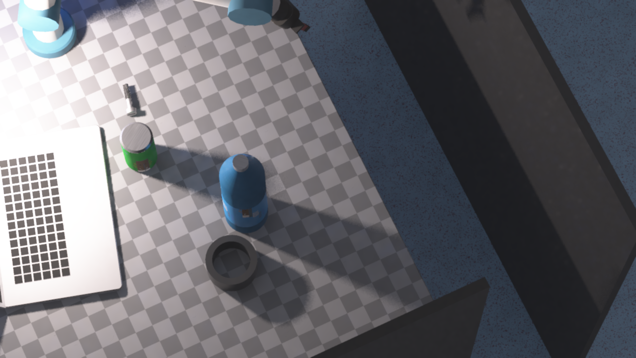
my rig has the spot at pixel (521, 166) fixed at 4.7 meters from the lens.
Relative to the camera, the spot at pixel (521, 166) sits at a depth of 4.7 meters.
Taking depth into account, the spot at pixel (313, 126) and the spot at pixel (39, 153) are 0.6 meters apart.
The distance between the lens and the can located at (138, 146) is 4.4 meters.
